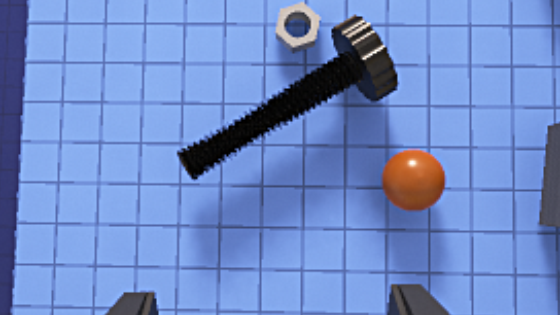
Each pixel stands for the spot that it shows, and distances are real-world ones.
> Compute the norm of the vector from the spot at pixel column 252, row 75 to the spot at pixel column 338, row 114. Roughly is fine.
About 5 centimeters.
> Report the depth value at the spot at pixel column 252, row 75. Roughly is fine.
About 26 centimeters.
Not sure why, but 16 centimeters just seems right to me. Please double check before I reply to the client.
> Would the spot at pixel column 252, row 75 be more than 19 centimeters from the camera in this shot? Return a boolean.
True
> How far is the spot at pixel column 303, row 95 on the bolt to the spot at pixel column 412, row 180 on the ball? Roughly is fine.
About 6 centimeters.
